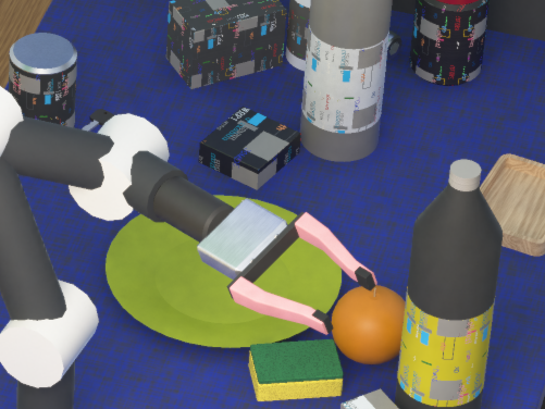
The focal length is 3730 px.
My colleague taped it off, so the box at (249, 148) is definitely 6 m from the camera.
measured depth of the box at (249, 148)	6 m
